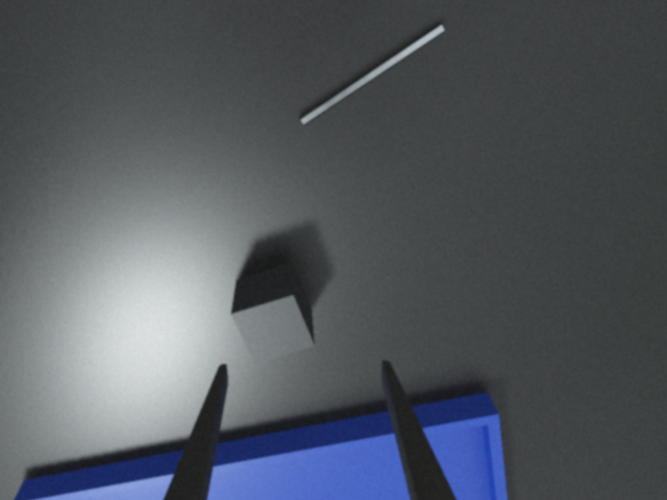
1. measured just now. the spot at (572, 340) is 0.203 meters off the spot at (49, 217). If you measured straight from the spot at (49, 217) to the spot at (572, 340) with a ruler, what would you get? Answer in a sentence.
I get 0.203 meters.
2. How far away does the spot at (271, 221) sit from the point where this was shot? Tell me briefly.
Depth: 0.191 meters.
